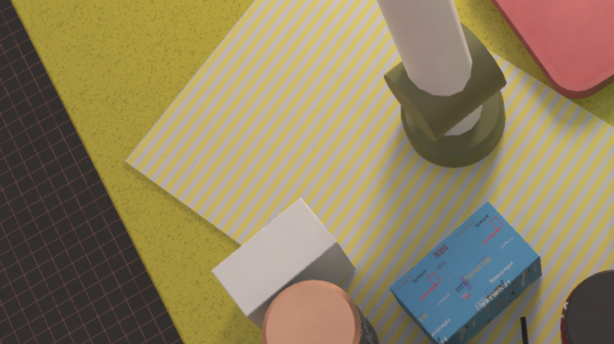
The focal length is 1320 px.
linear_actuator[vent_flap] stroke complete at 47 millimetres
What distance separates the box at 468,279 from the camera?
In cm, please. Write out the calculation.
True size ≈ 10.4 cm
Opposite edges: (417, 325), (517, 234)
Apparent size = √((517 − 417)² + (325 − 234)²) = 135 px
Depth = focal length × true size ÷ apparent size = 1320 × 10.4 ÷ 135 = 101.7 cm
